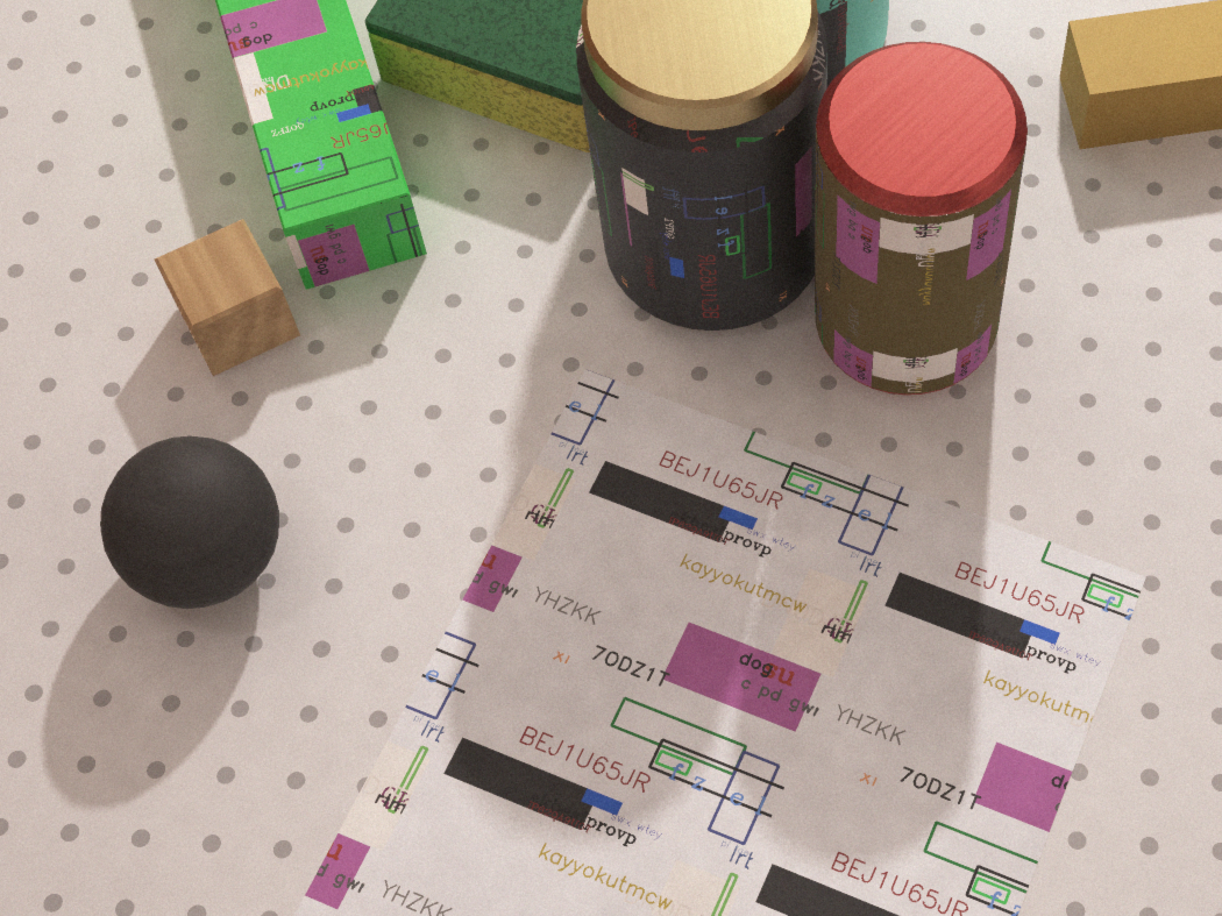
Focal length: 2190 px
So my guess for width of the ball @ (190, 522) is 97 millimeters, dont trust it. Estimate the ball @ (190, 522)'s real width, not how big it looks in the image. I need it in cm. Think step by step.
Depth ≈ 70.8 cm
Opposite edges: (100, 522), (278, 522)
Span in the image = 278 - 100 = 178 px
Real span = depth × span in the image / focal length = 70.8 × 178 / 2190 = 5.8 cm
